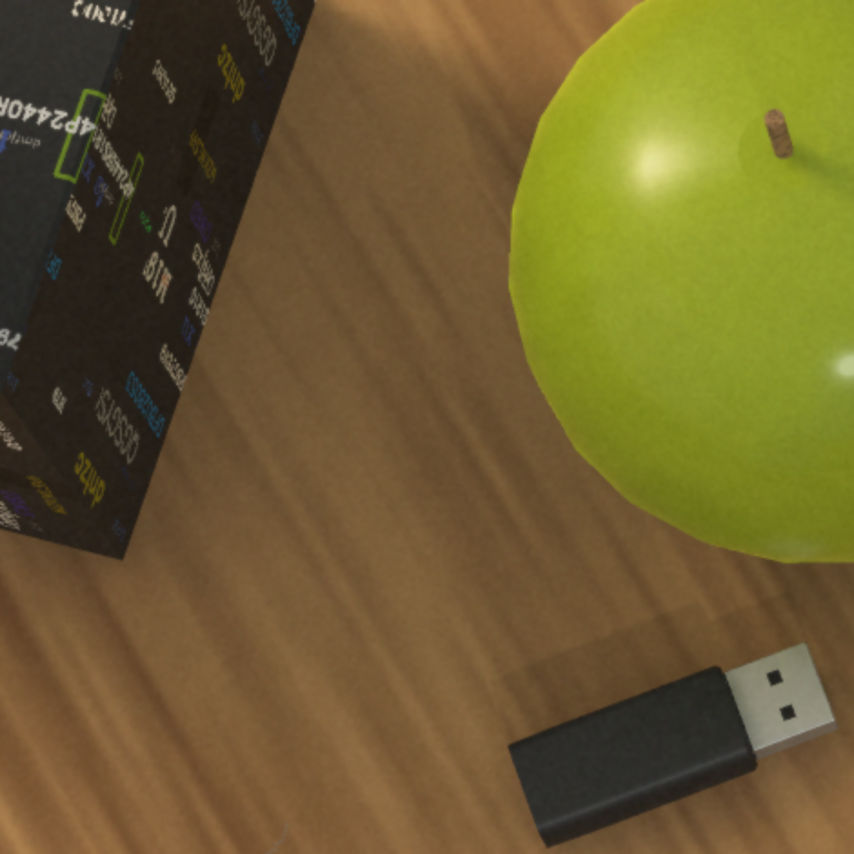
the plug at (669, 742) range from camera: 75.5 centimeters.
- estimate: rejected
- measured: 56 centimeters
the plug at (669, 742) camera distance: 56 centimeters.
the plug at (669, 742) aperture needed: 1.1 centimeters.
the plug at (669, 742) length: 3.2 centimeters.
